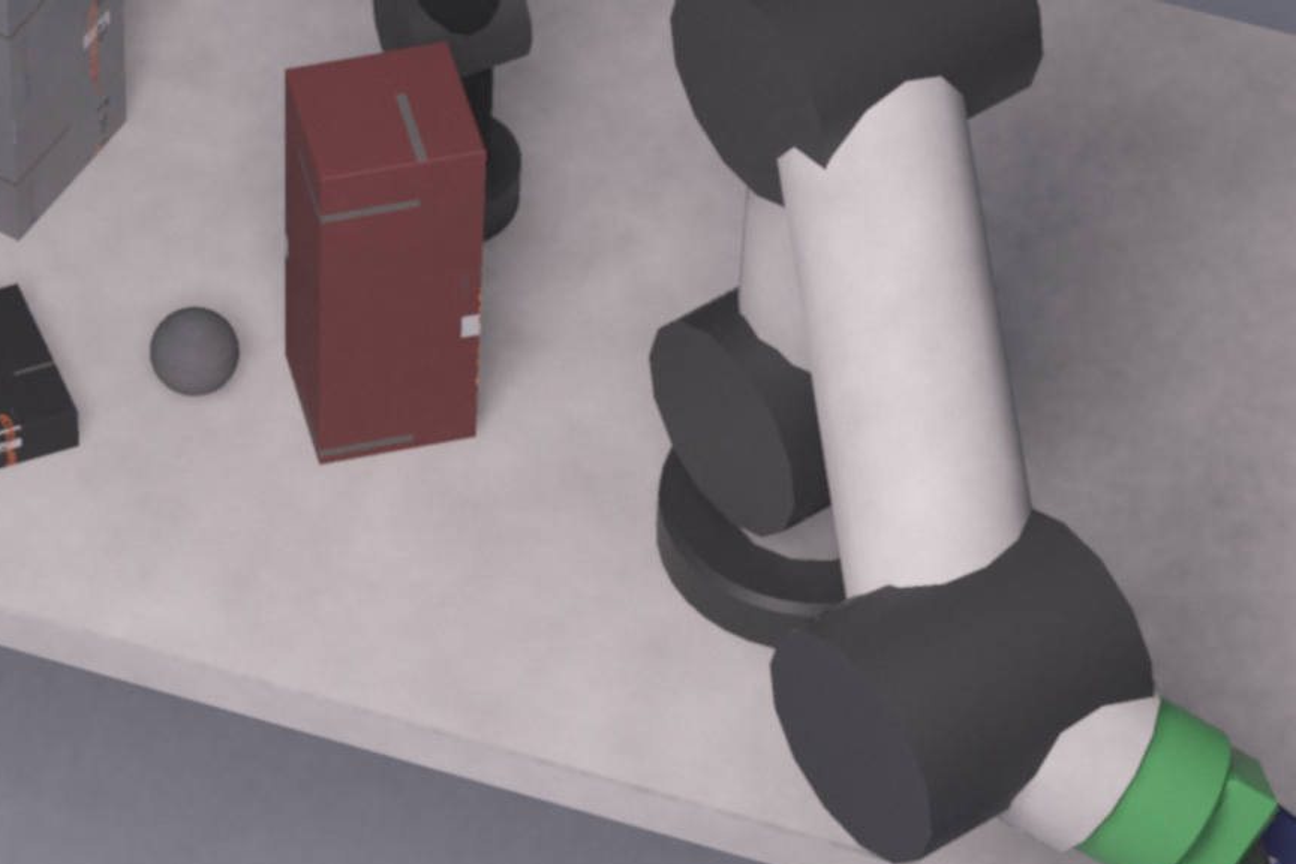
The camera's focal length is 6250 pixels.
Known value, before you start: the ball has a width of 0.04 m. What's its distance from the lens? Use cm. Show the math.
True span ≈ 4.0 cm (as stated)
Edges: (150, 351), (238, 351)
Span in the image = 238 - 150 = 88 px
Distance = focal length × true span / span in the image = 6250 × 4.0 / 88 = 284.1 cm
